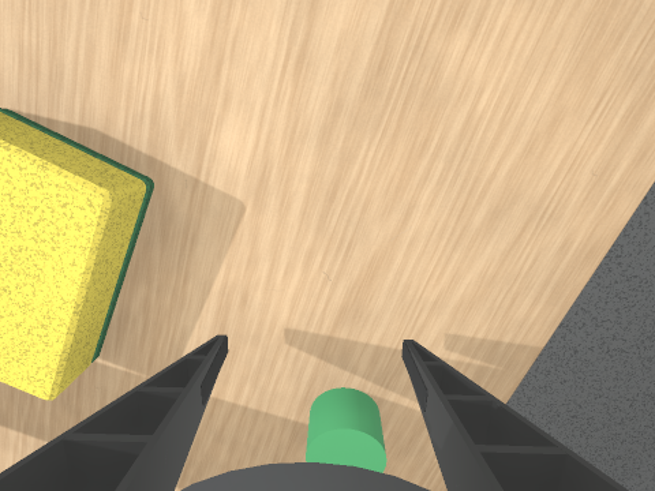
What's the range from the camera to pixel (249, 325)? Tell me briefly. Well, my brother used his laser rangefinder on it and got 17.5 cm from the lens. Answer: That's 17.5 cm.
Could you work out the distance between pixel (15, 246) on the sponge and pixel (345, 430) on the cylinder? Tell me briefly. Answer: 15.9 cm
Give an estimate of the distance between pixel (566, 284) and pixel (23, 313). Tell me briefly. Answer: 23.9 cm
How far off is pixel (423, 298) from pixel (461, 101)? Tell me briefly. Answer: It comes to 8.8 cm.
